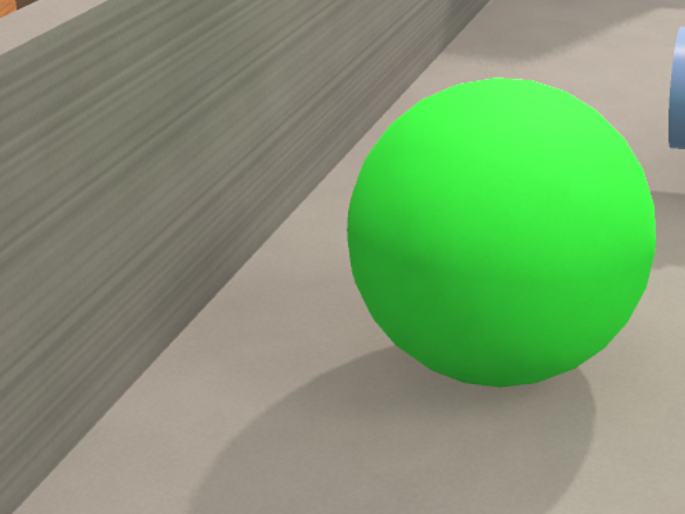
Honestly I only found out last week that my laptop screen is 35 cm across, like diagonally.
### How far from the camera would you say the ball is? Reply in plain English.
Depth: 21.1 cm.

